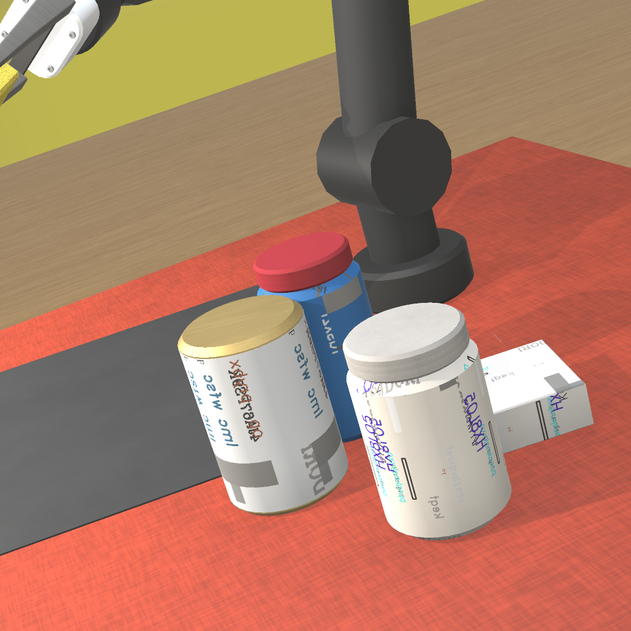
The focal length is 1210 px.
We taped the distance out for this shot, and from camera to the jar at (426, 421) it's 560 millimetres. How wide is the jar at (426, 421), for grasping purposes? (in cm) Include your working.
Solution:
Distance ≈ 56.0 cm (your figure)
Edges: (363, 438), (491, 406)
Size in pixels = √((491 - 363)² + (438 - 406)²) = 132 px
Physical size = distance · size in pixels / focal length = 56.0 · 132 / 1210 = 6.1 cm
